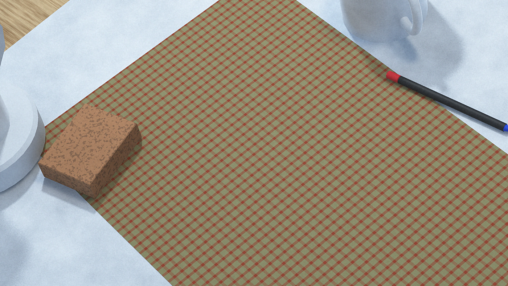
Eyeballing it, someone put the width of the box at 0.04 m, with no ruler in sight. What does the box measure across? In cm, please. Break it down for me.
Distance from the camera: about 132.7 cm
Edges: (63, 184), (116, 115)
Size in the image = sqrt((116 - 63)^2 + (184 - 115)^2) = 87 px
Focal length: about 1320 px
Actual size = distance from the camera * size in the image / focal length = 132.7 * 87 / 1320 = 8.7 cm
